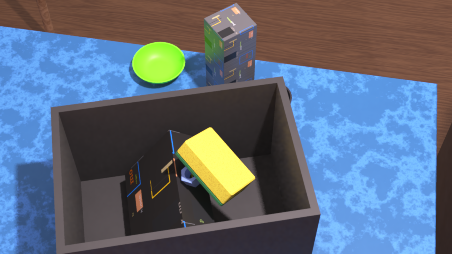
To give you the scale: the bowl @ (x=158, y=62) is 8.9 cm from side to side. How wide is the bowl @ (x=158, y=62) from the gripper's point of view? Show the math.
Physical span = 8.9 cm (as stated)
No estimate is needed, so the answer is 8.9 cm.
